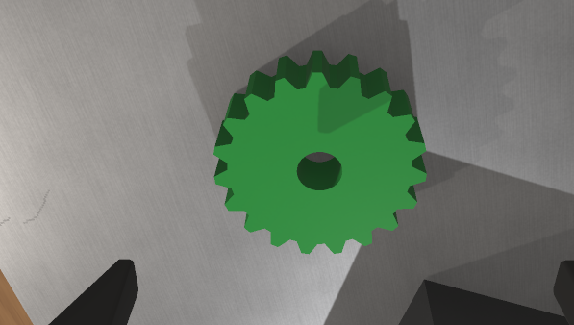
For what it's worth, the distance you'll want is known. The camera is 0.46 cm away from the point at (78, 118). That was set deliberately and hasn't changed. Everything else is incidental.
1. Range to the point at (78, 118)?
It looks closer to 18.5 cm, so I'd double-check that 0.46 cm.
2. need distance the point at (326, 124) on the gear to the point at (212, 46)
around 3.9 cm
